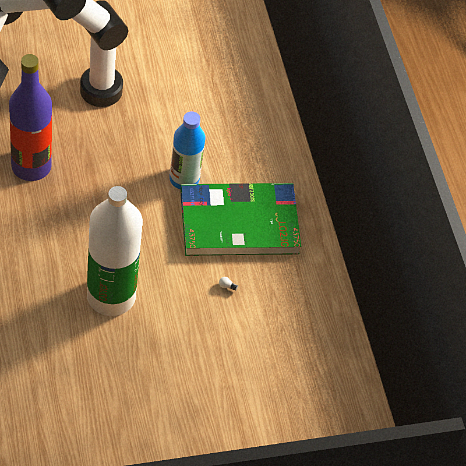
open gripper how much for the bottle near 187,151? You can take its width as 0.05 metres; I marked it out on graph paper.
0.05 metres

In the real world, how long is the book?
approx. 0.19 metres

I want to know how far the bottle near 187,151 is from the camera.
approx. 2.52 metres

